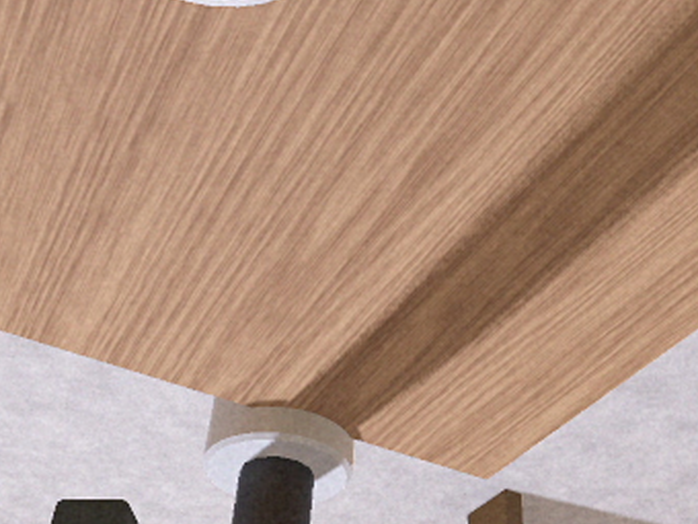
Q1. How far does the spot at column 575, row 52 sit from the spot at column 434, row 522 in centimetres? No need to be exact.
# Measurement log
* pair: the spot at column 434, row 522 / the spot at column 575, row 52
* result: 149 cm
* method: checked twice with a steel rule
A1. The answer is 149 cm.

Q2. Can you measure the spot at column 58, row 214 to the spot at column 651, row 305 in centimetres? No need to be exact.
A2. 23 cm

